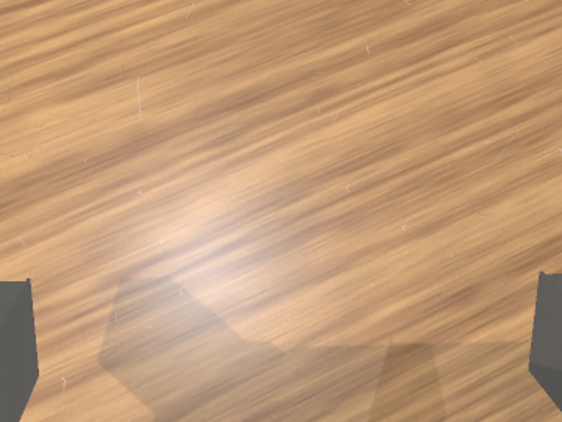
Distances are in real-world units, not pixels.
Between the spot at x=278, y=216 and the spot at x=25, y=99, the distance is 7.8 cm.
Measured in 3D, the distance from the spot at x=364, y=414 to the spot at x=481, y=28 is 12.5 cm.
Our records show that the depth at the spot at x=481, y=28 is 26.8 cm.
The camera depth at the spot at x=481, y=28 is 26.8 cm.
